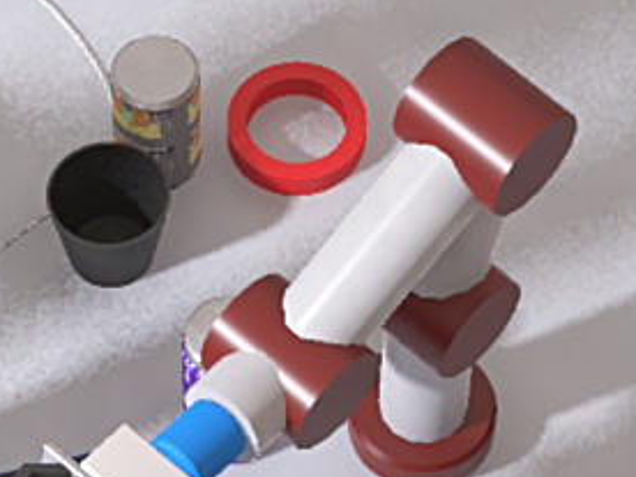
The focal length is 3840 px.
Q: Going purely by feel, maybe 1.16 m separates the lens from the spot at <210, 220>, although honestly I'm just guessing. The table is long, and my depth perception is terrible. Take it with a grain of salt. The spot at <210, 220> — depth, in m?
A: 2.89 m
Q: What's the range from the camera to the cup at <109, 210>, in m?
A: 2.88 m
